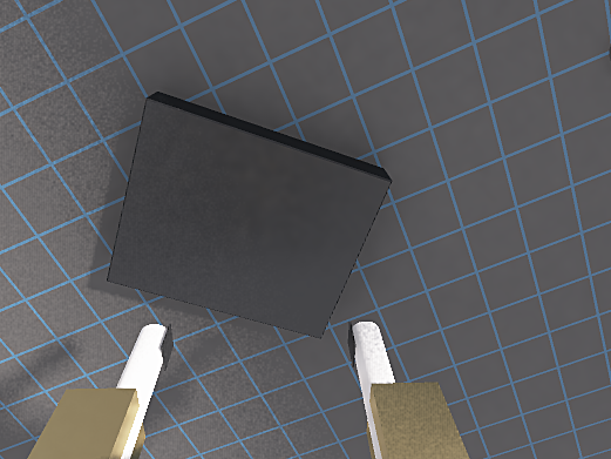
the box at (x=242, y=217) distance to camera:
24 centimeters.
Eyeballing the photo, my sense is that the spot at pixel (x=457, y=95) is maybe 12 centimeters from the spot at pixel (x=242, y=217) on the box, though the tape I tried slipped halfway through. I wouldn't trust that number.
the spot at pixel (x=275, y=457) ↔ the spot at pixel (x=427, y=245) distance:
20 centimeters.
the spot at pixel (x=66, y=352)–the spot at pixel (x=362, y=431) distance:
21 centimeters.
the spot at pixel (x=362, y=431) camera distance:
33 centimeters.
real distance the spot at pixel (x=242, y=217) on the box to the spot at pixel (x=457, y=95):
13 centimeters.
